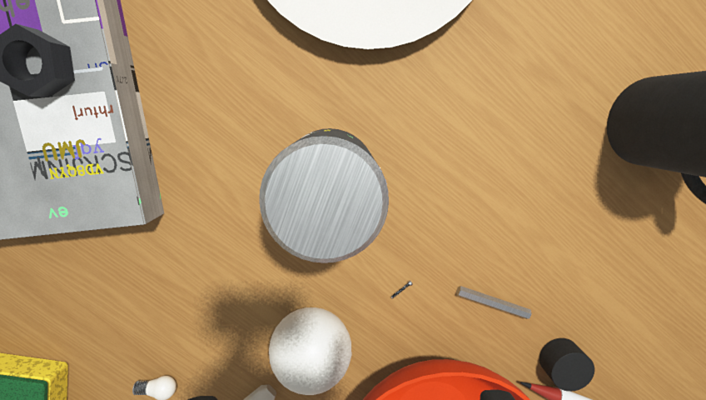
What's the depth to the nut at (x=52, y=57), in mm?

265 millimetres

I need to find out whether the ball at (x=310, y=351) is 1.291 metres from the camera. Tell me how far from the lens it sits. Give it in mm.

304 millimetres

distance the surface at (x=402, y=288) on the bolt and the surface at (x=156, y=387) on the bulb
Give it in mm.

230 millimetres

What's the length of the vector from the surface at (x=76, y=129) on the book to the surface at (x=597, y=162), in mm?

403 millimetres

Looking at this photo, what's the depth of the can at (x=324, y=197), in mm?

231 millimetres

